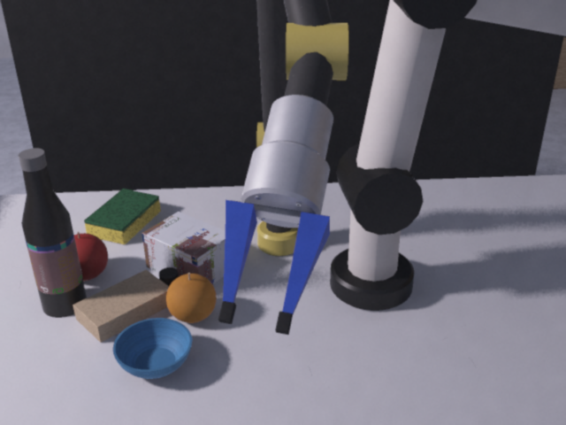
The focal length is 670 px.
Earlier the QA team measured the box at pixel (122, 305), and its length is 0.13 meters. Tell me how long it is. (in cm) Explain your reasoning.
Actual span ≈ 13.0 cm (from the question)
So the length is 13.0 cm.
